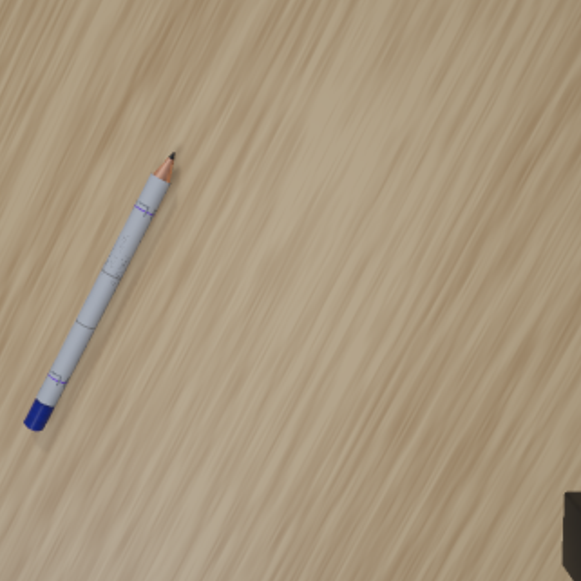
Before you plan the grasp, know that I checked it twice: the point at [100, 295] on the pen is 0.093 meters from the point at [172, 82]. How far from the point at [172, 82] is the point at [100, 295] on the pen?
0.093 meters.
